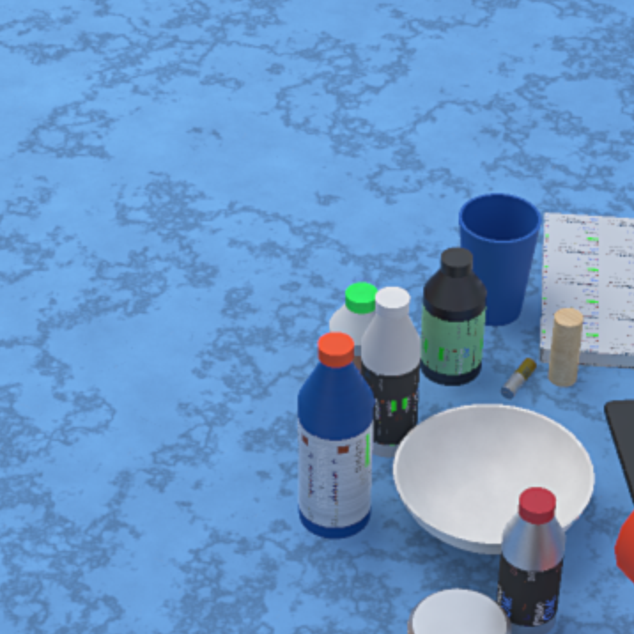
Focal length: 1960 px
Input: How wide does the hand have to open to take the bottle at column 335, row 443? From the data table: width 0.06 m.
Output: 0.06 m
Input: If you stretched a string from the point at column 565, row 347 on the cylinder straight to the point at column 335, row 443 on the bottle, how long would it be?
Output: I get 0.3 m.
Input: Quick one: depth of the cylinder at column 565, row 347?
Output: The depth is 1.8 m.
